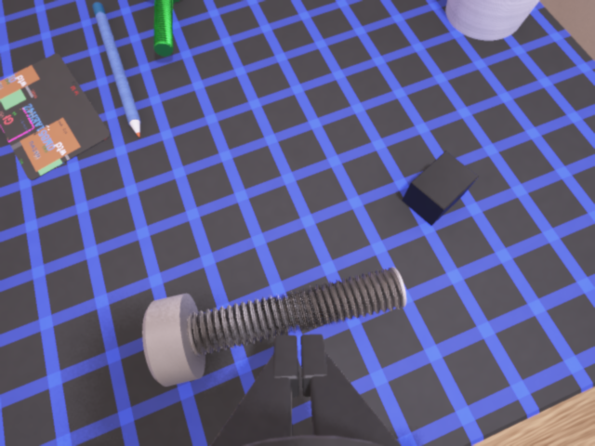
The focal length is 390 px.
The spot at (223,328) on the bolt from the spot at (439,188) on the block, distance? 12.4 cm
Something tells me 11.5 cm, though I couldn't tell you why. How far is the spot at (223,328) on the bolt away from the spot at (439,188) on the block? 12.4 cm
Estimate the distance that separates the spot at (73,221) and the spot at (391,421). 19.8 cm
